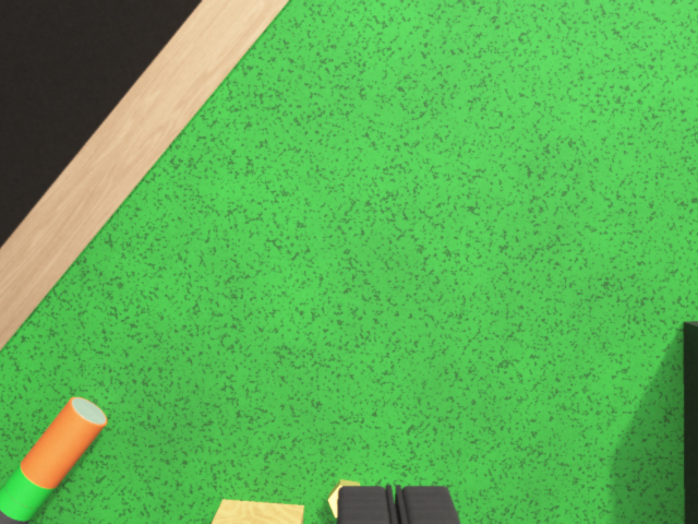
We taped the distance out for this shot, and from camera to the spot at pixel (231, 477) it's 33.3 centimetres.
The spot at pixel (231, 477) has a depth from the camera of 33.3 centimetres.
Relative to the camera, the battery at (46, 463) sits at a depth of 31.5 centimetres.
